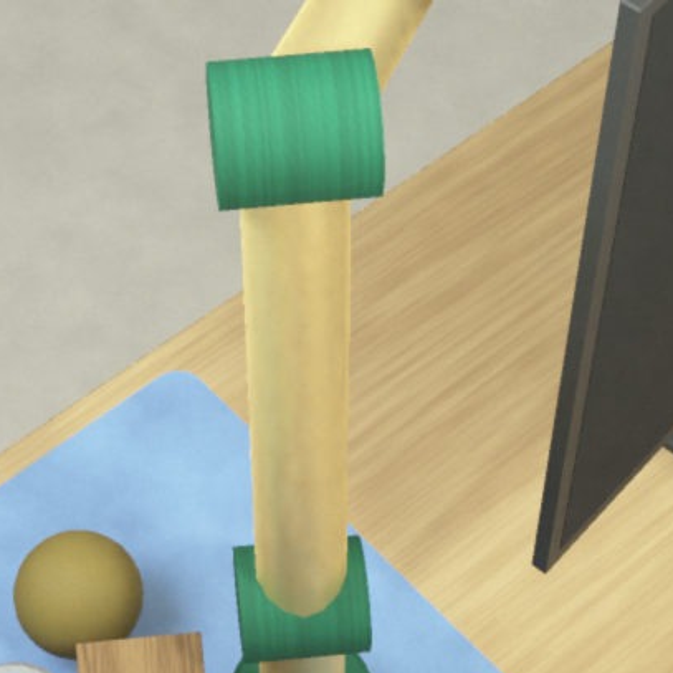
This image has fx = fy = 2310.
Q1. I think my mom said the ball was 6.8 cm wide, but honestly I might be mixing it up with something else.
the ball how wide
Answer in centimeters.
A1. 6.5 cm

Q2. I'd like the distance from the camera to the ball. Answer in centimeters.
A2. 114.9 cm

